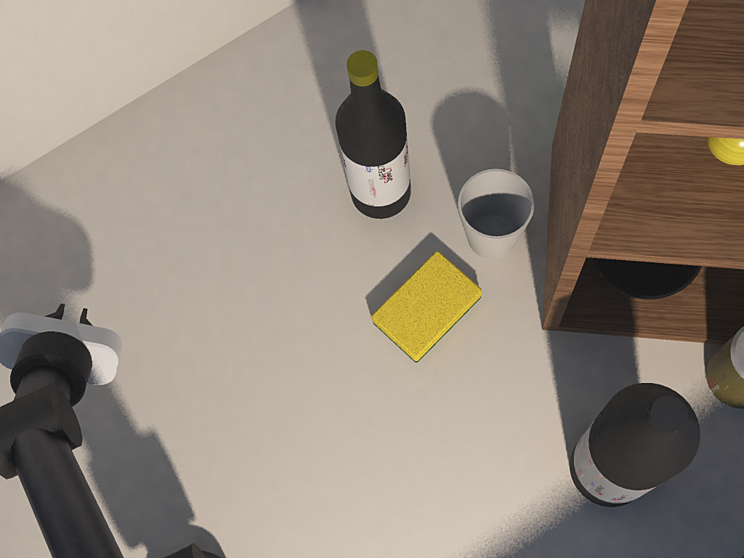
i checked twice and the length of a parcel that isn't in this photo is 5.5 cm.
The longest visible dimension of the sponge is 11.6 cm.
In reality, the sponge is 7.8 cm wide.
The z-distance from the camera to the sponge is 114.9 cm.
